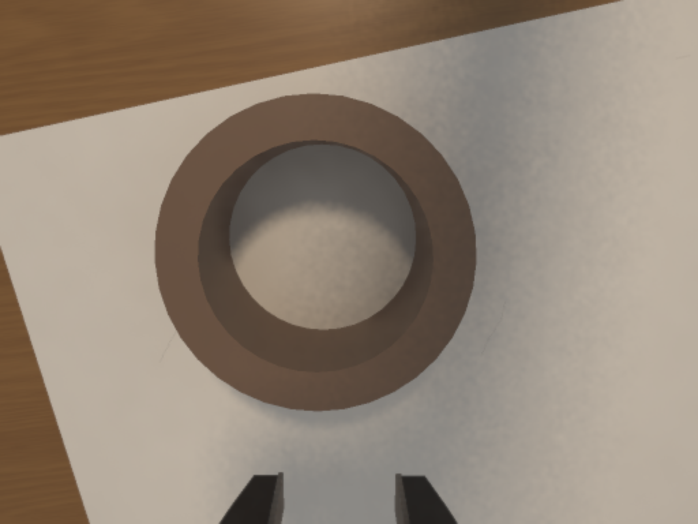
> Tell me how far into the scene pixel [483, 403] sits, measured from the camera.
roughly 0.24 m
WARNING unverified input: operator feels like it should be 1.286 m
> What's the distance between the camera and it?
roughly 0.24 m
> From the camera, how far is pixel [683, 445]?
roughly 0.243 m
